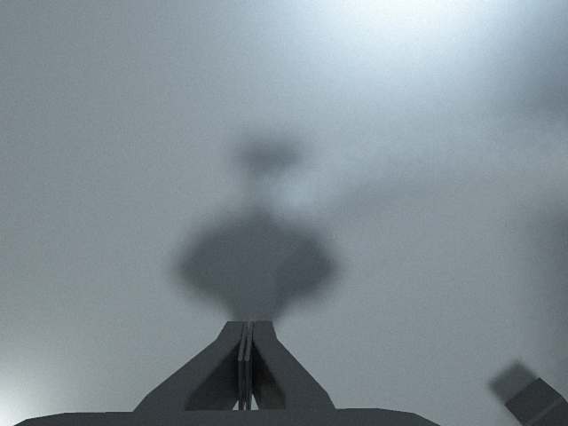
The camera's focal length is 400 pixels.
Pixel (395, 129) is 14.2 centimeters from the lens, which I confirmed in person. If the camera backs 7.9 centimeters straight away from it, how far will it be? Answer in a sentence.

That would be 22.1 centimeters.

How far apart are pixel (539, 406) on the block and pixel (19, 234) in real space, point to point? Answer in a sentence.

The 3D distance between pixel (539, 406) on the block and pixel (19, 234) comes to 20 centimeters.

